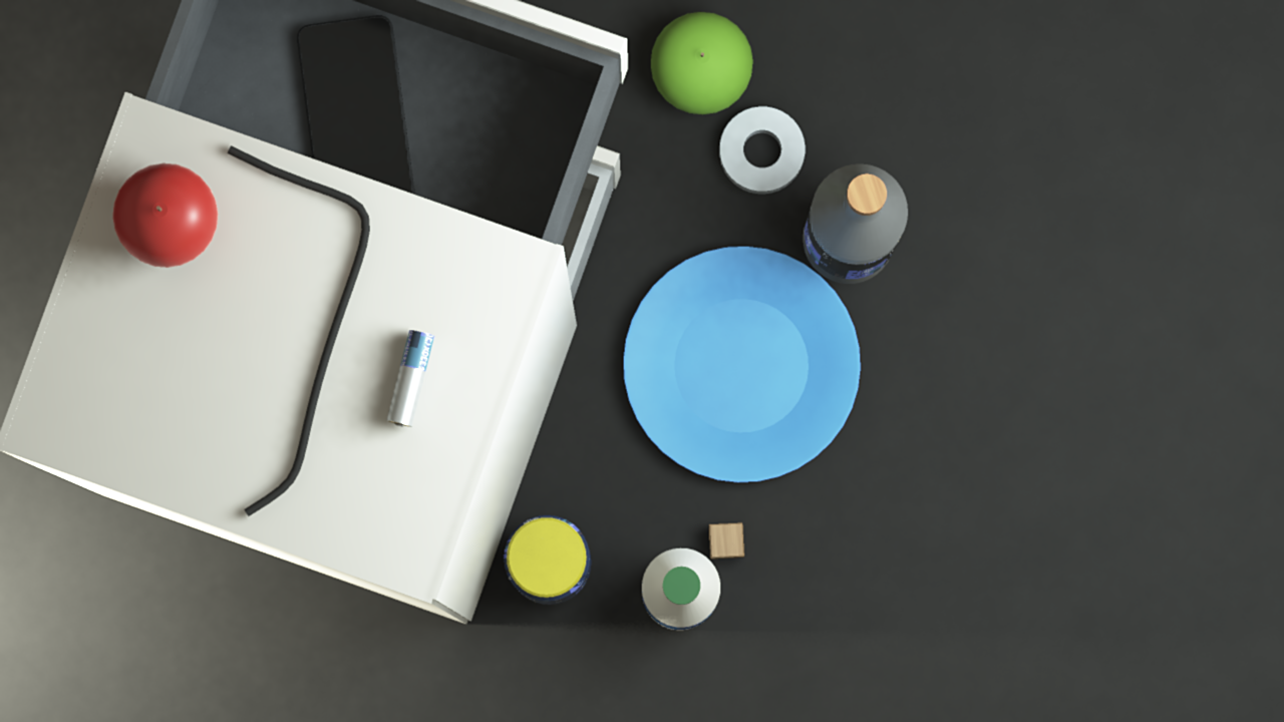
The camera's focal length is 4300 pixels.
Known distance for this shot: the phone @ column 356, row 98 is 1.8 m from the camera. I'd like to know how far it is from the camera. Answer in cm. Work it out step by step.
Depth = 180.0 cm (given)
There's nothing to calculate: the depth is 180.0 cm.
